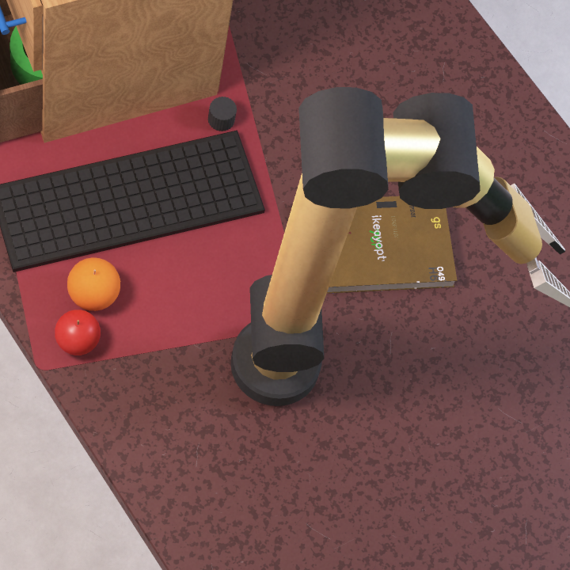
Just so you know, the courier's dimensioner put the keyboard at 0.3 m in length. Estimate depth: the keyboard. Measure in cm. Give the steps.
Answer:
True span ≈ 30.0 cm (given)
Endpoints: (1, 229), (251, 170)
Span in the image = √((251 - 1)² + (229 - 170)²) = 257 px
Focal length ≈ 2010 px
Distance from the camera = focal length × true span / span in the image = 2010 × 30.0 / 257 = 234.6 cm
